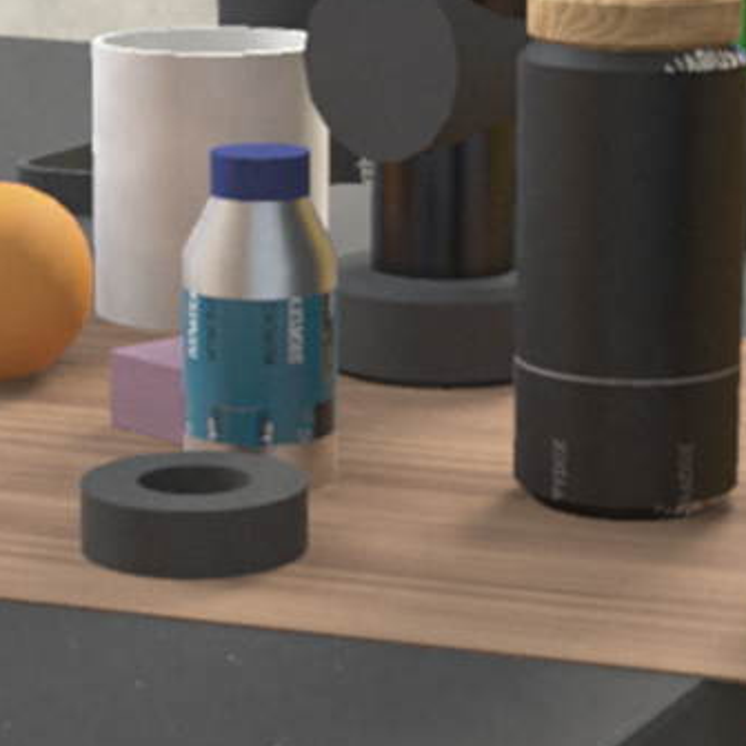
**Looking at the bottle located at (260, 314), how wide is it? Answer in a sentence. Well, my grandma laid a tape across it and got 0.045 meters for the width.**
I'll go with the given 0.045 meters.

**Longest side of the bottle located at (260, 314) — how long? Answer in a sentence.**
It's 0.091 meters long.

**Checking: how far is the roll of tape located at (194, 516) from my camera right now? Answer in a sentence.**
It's 0.758 meters away.

